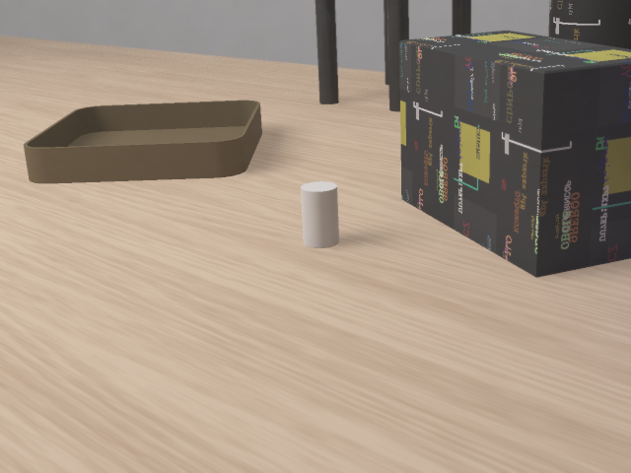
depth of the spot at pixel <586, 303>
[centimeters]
33.6

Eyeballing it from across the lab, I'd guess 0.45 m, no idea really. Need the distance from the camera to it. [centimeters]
33.6

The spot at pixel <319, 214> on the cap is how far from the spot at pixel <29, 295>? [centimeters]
13.2

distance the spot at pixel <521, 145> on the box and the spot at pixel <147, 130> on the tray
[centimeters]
37.2

